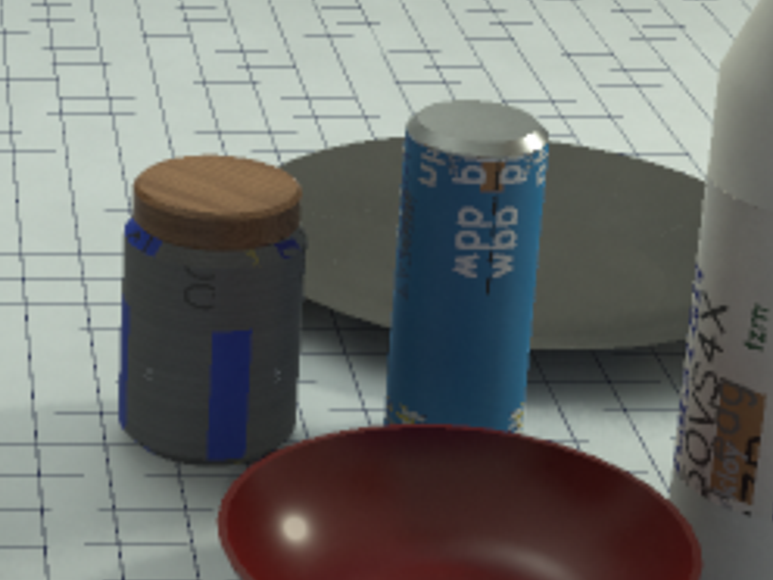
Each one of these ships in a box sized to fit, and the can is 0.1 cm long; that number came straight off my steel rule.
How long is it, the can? I think there's been a mix-up: it looks like 12 cm, not 0.1 cm.
